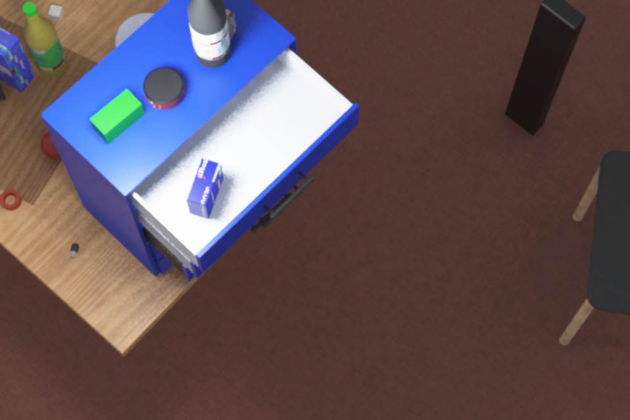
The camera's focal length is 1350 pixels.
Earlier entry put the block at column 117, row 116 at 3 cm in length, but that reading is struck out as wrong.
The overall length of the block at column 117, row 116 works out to 11 cm.
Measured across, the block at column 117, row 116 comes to 6 cm.
